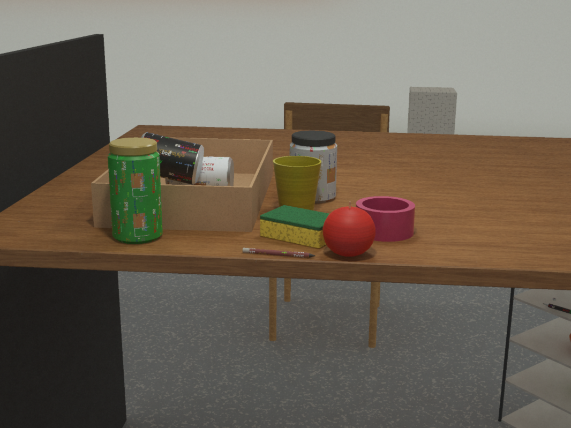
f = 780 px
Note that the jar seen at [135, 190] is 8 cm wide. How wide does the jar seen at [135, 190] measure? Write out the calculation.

Actual span ≈ 8.0 cm, as given
There's nothing to calculate: the width is 8.0 cm.
